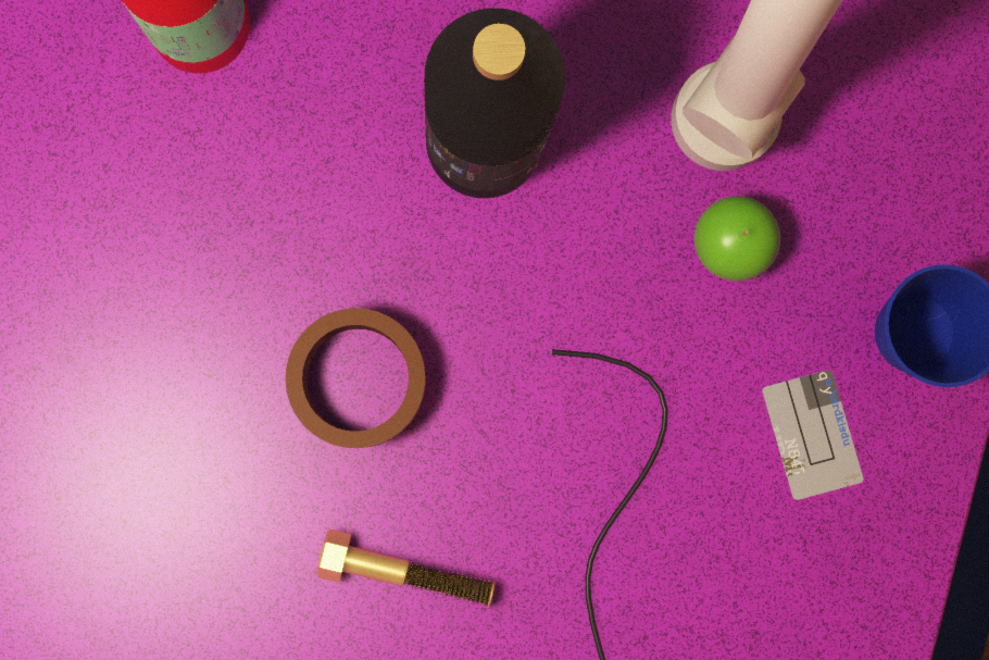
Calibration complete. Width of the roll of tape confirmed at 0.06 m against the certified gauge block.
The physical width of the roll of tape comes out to 0.06 m.
